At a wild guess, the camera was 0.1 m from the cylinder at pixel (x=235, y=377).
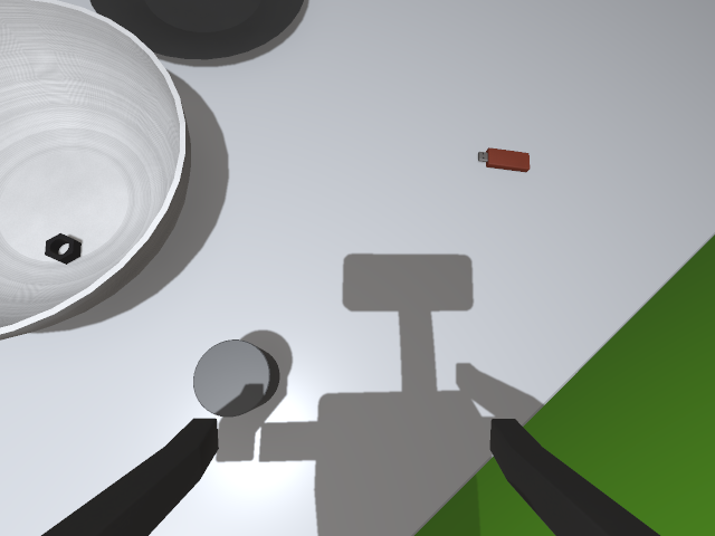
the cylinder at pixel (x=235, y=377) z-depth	0.19 m
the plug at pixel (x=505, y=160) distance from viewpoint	0.3 m
